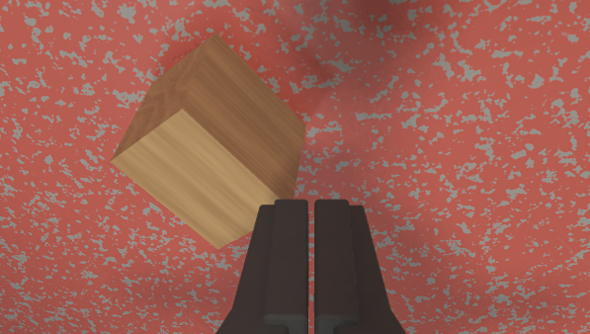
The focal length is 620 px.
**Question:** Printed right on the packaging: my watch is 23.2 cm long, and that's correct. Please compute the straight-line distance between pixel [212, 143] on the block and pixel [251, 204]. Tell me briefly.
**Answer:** Estimated: 1.8 cm.

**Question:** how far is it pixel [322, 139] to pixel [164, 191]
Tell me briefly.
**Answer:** About 4.7 cm, straight-line.

